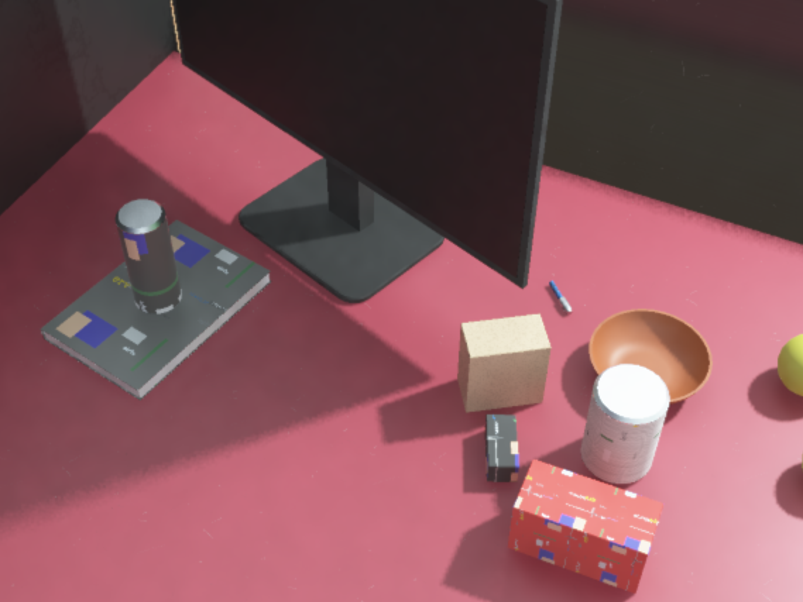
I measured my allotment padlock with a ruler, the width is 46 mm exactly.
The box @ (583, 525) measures 126 mm across.
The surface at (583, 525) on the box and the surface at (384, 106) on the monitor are 477 mm apart.
